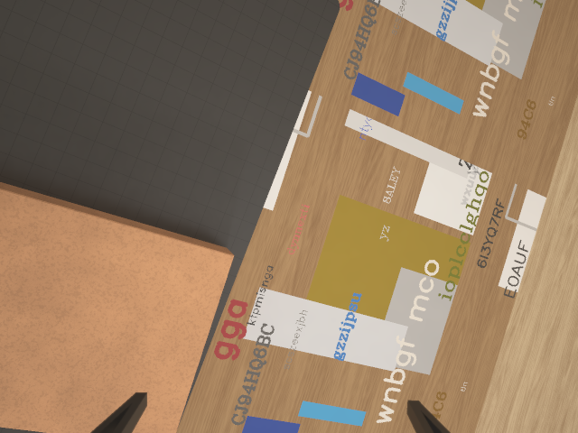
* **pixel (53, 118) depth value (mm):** 318
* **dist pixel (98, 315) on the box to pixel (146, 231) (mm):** 74
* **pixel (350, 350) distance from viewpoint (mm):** 416
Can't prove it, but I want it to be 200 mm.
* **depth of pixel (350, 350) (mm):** 416
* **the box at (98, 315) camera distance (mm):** 296
